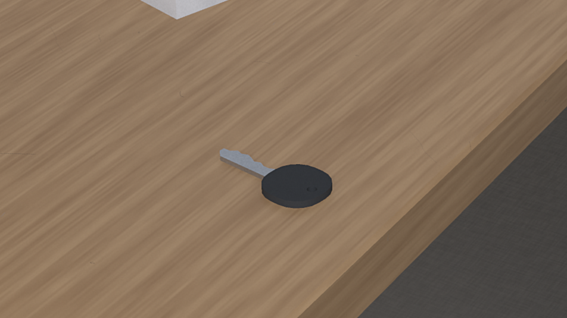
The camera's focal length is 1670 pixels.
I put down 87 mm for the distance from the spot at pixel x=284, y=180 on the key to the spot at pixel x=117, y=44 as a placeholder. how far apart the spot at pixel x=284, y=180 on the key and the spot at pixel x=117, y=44 Around 147 mm
